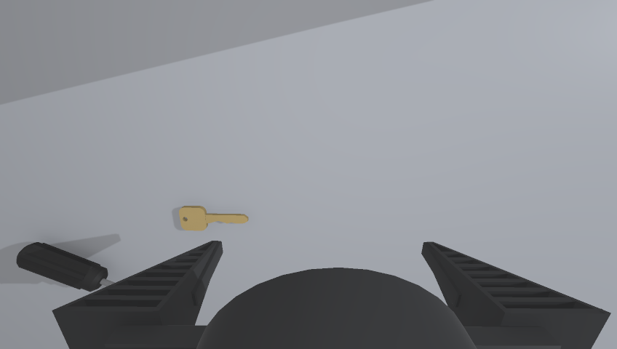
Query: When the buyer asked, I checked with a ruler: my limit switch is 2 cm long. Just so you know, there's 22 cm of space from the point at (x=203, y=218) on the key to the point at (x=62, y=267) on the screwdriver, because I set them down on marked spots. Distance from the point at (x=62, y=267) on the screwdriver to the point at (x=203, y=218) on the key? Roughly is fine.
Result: The straight-line distance between the point at (x=203, y=218) on the key and the point at (x=62, y=267) on the screwdriver is 22 cm.
